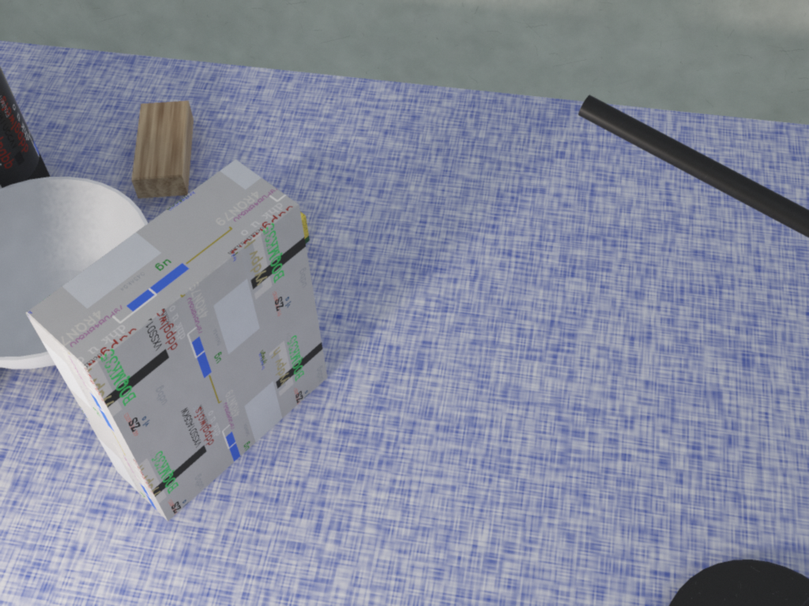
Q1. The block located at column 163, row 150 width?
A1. 2 inches

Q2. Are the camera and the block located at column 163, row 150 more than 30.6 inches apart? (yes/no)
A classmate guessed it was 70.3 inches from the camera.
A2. yes

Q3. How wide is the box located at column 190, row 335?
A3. 7.1 inches

